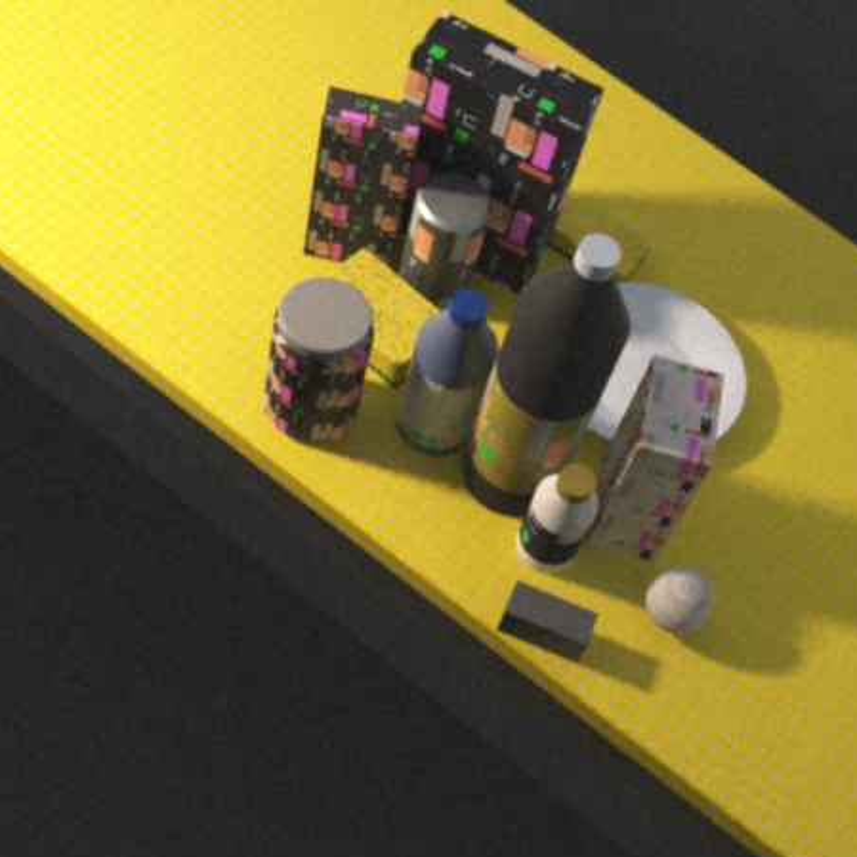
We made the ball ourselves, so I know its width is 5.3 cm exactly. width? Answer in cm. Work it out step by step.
True span ≈ 5.3 cm (given)
So the width is 5.3 cm.
